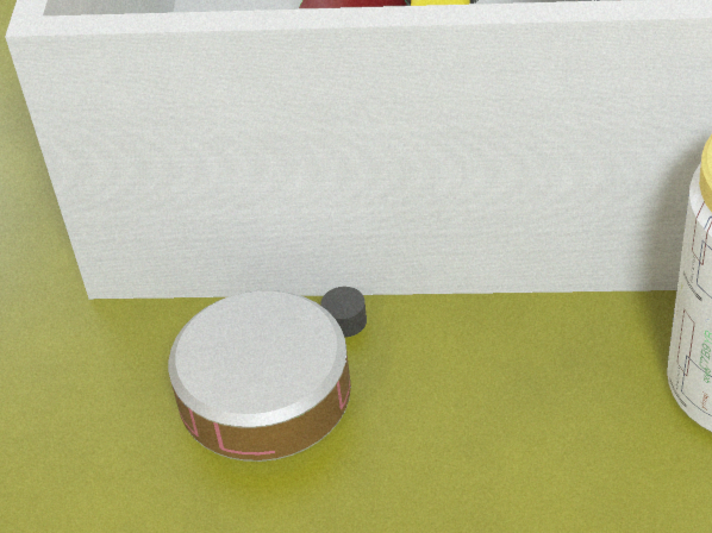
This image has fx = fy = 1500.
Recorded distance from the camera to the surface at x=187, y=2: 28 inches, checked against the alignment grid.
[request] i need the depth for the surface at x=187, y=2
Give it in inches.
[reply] 28 inches
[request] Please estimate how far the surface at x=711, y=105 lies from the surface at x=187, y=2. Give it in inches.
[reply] 11.7 inches
